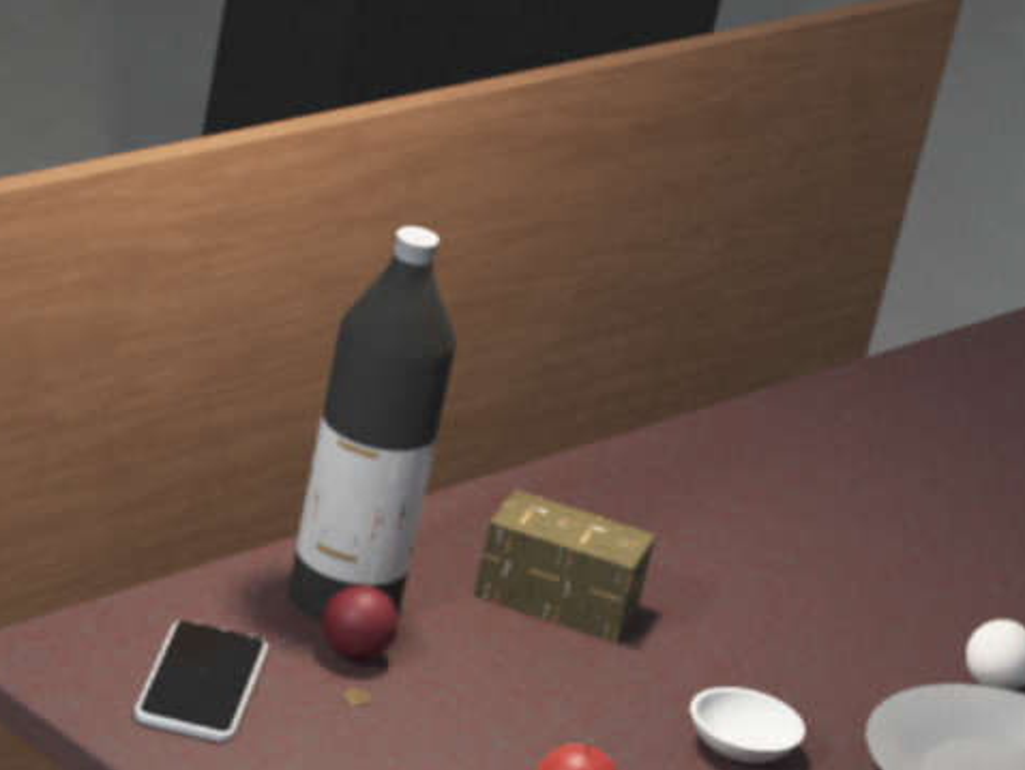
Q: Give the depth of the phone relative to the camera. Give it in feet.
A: 9.1 ft
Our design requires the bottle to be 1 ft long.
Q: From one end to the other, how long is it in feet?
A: 0.9 ft
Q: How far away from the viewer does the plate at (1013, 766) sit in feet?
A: 9.6 ft
